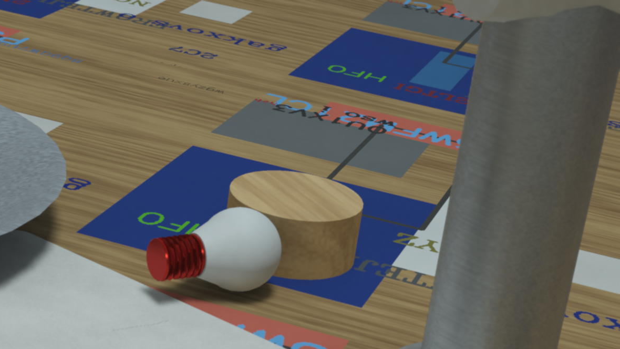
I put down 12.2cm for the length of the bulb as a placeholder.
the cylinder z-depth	62.7cm
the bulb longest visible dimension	5cm
